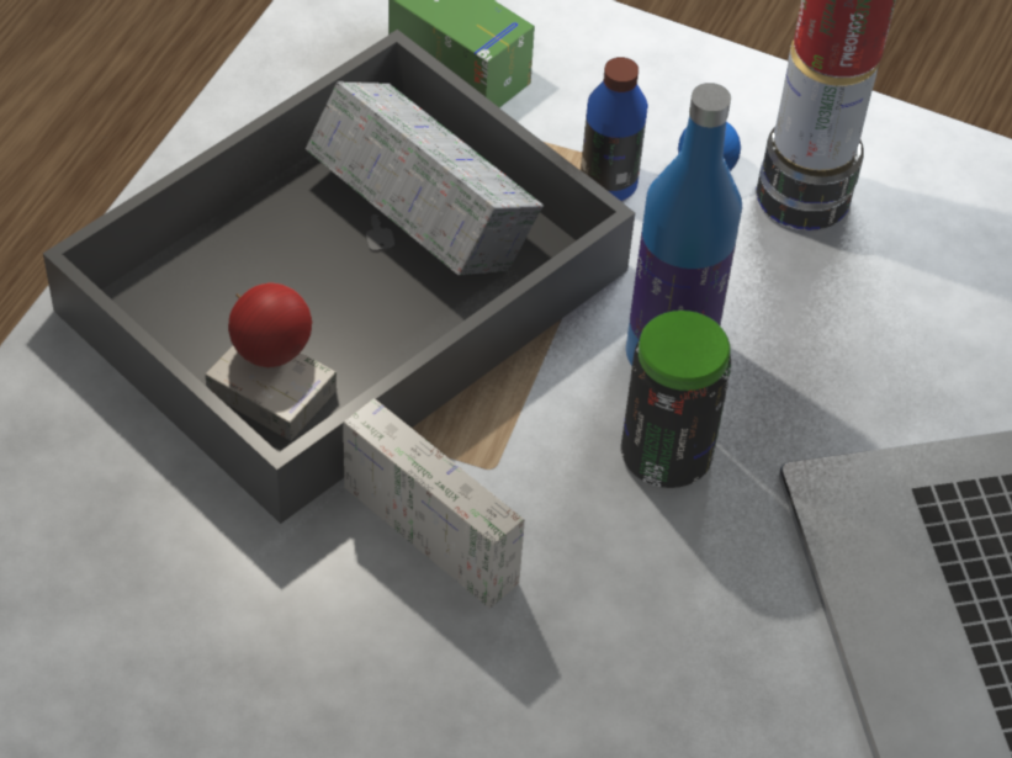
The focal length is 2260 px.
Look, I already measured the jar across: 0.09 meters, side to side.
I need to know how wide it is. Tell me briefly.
In reality, the jar is 0.09 meters wide.
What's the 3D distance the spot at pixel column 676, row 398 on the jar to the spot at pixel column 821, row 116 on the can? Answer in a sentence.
As the crow flies, the spot at pixel column 676, row 398 on the jar to the spot at pixel column 821, row 116 on the can is 0.39 meters.
